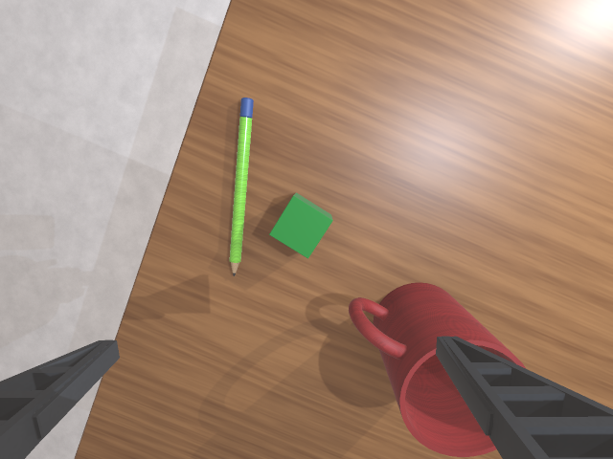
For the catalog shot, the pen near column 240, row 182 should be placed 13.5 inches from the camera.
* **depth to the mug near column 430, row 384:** 10.4 inches.
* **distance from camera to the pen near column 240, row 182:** 10.5 inches.
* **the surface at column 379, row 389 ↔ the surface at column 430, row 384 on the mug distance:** 2.2 inches.
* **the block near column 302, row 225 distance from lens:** 9.6 inches.
